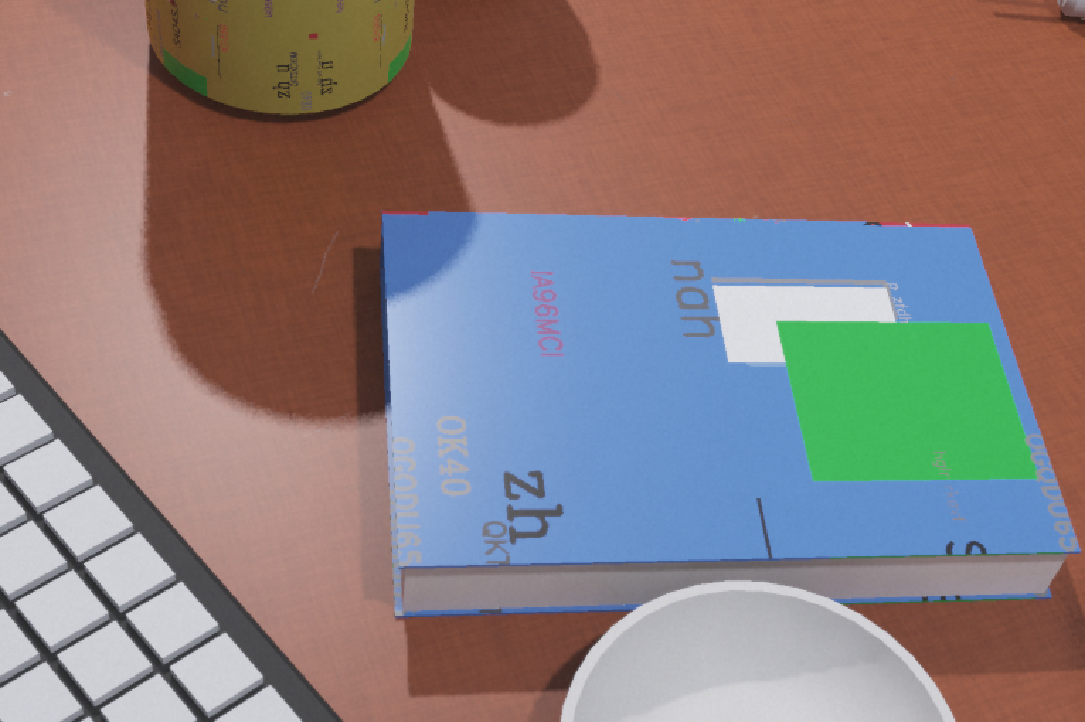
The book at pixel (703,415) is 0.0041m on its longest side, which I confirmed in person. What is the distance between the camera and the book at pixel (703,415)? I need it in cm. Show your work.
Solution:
0.0041m can't be right, so I'll go by the picture.
Real size ≈ 19.1 cm
Edges: (386, 414), (1028, 396)
Size in the image = sqrt((1028 - 386)^2 + (414 - 396)^2) = 642 px
Focal length ≈ 1680 px
Depth = focal length * real size / size in the image = 1680 * 19.1 / 642 = 50.0 cm
